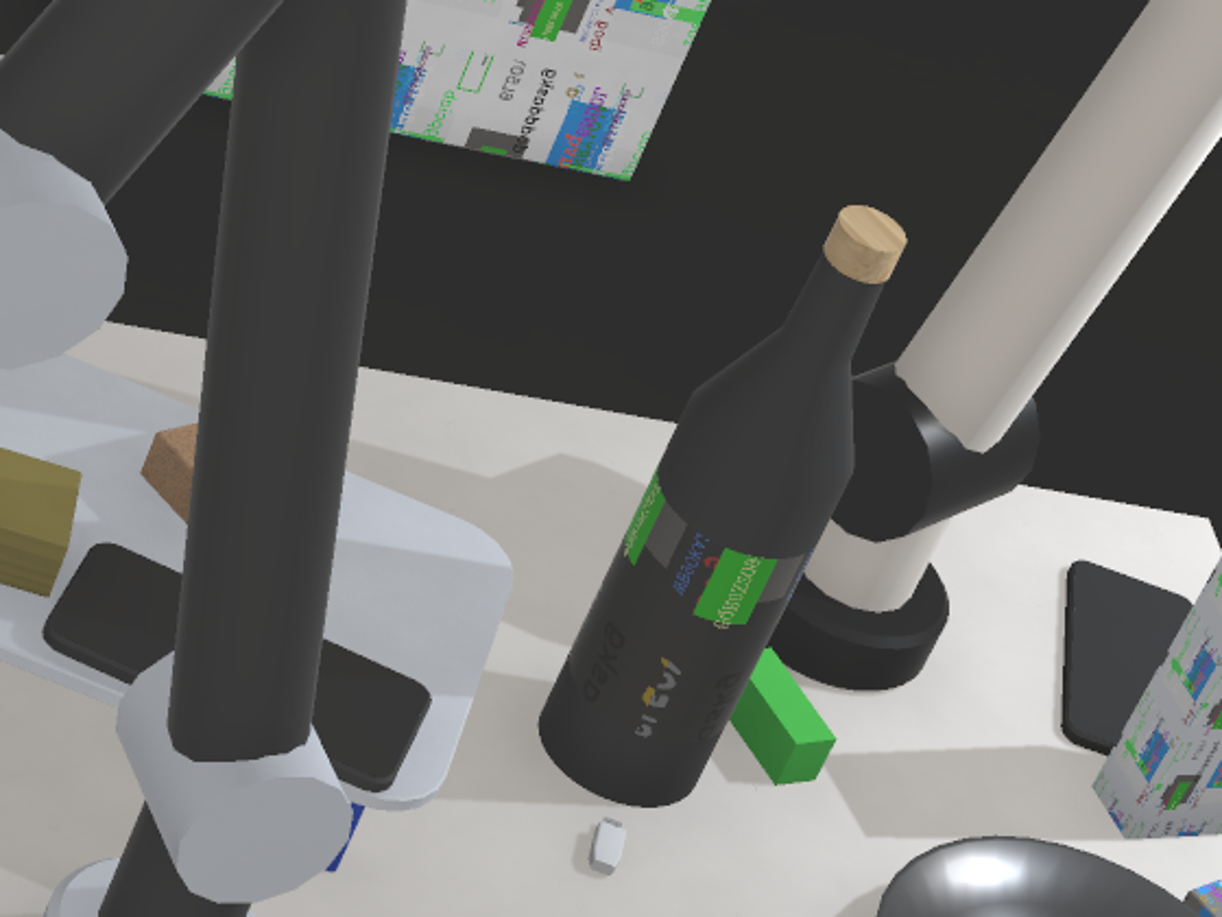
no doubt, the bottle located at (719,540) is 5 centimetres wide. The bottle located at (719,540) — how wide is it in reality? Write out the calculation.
Physical size ≈ 5.0 cm (from the question)
No estimate is needed, so the answer is 5.0 cm.
